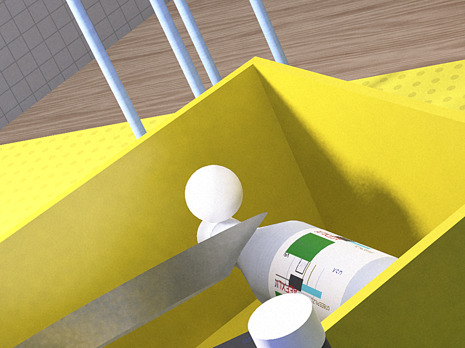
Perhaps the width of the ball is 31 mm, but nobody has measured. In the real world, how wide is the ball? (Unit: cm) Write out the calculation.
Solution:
Distance from the camera ≈ 87.5 cm
Opposite edges: (188, 181), (239, 206)
Size in the image = √((239 - 188)² + (206 - 181)²) = 57 px
Focal length ≈ 1280 px
Real size = distance from the camera × size in the image / focal length = 87.5 × 57 / 1280 = 3.9 cm
